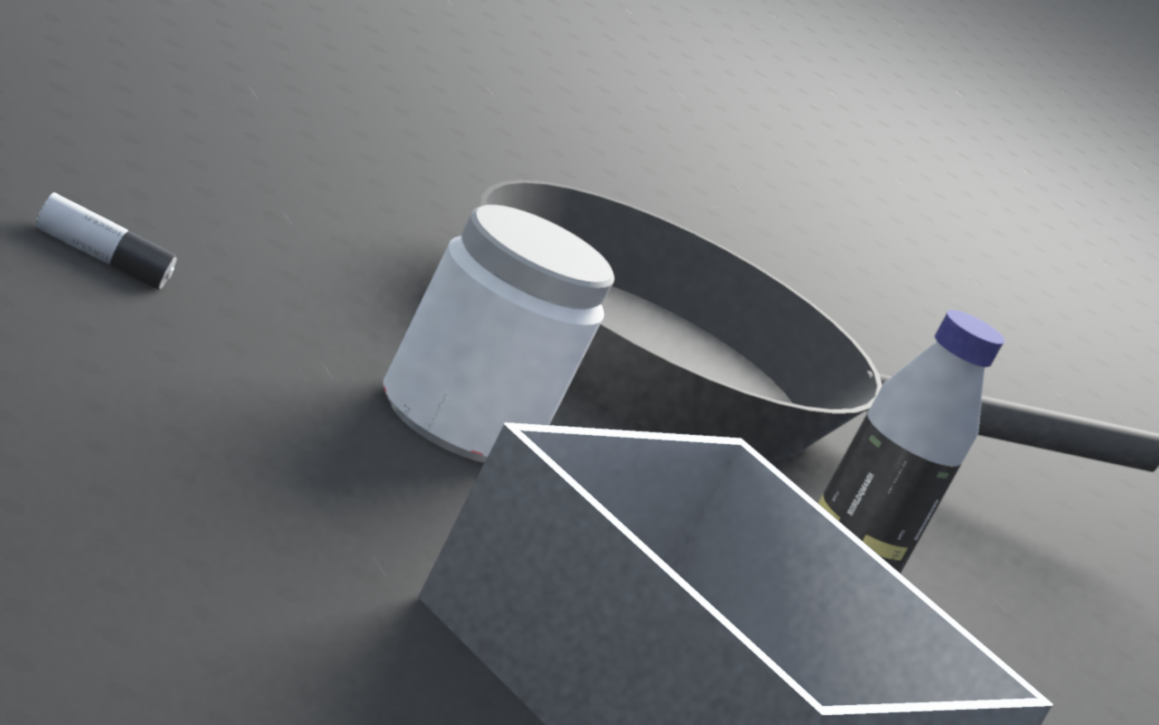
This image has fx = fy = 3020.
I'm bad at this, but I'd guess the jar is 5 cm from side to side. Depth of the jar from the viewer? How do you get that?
True size ≈ 7.8 cm
Endpoints: (423, 298), (574, 374)
Apparent size = √((574 - 423)² + (374 - 298)²) = 169 px
Depth = focal length · true size / apparent size = 3020 · 7.8 / 169 = 139.4 cm
